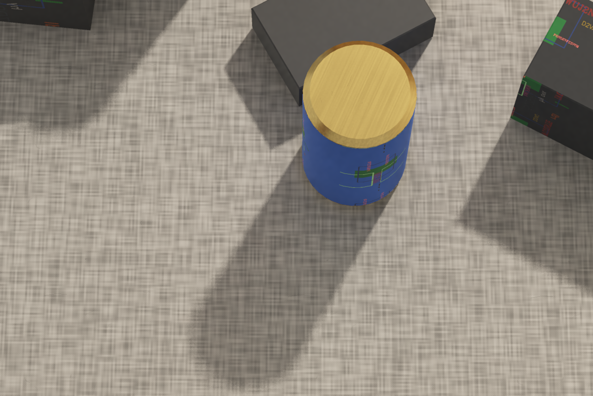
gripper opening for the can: 2.6in
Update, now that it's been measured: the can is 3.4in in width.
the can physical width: 3.4in
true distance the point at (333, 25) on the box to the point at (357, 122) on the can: 6.8in
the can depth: 57.3in
